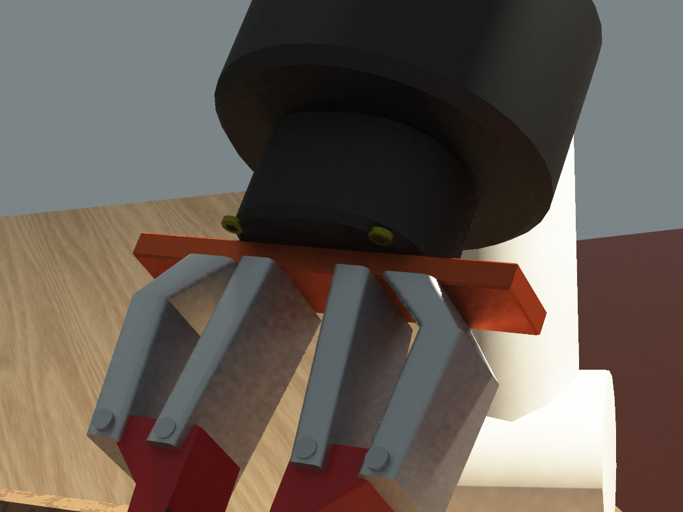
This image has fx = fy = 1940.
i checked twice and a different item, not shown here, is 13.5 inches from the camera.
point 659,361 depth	170.8 inches.
